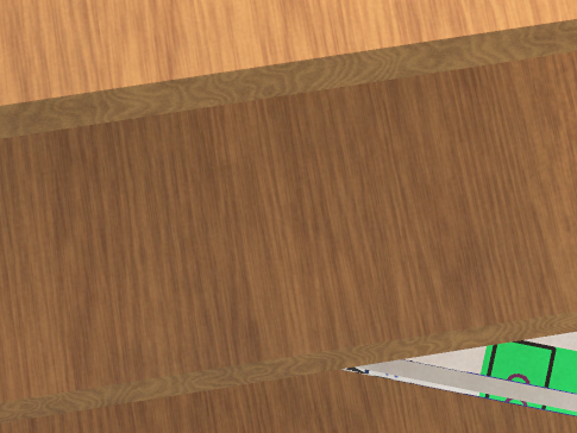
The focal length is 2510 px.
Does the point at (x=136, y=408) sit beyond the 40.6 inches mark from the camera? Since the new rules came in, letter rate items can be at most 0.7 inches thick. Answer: No
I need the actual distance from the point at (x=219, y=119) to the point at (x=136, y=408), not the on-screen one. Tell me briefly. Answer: It's about 6.7 inches.
